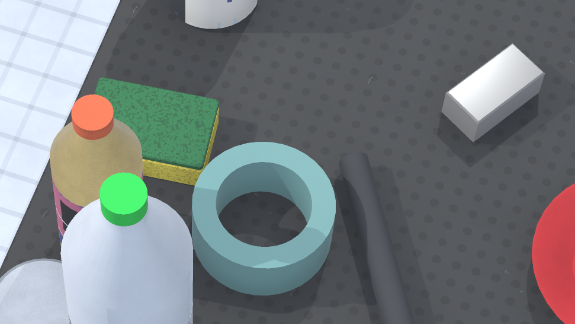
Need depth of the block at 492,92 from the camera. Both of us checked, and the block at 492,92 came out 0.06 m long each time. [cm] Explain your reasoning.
Physical size = 6.0 cm, as given
Opposite edges: (453, 122), (532, 61)
Apparent size = √((532 − 453)² + (122 − 61)²) = 100 px
Focal length ≈ 1860 px
Distance from the camera = focal length × physical size / apparent size = 1860 × 6.0 / 100 = 111.6 cm
